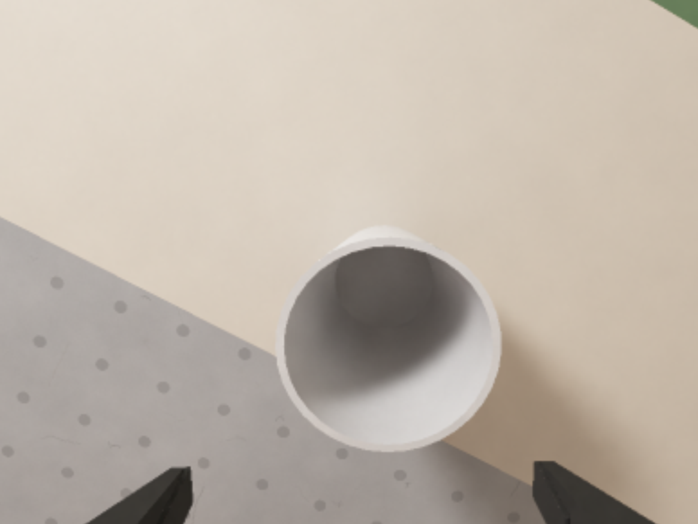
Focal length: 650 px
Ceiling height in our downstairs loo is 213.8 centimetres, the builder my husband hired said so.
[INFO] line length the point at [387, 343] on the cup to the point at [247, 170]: 11.2 centimetres
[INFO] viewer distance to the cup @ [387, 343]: 32.3 centimetres
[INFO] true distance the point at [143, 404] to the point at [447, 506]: 18 centimetres
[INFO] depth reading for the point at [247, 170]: 33.2 centimetres
